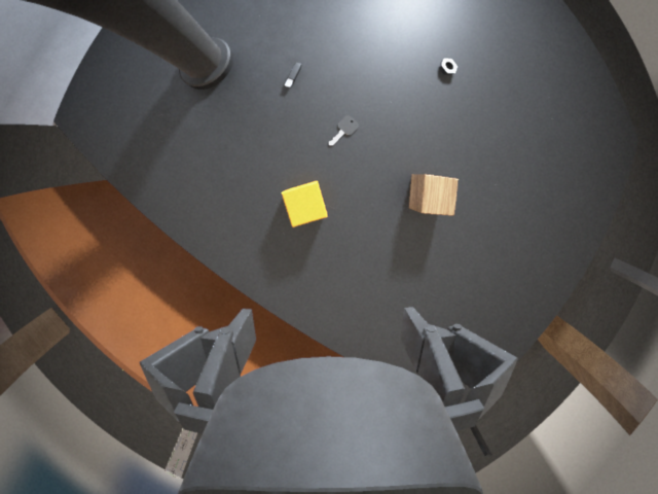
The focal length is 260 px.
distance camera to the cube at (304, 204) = 33 cm
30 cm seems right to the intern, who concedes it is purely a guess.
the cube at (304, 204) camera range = 33 cm
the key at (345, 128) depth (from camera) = 35 cm
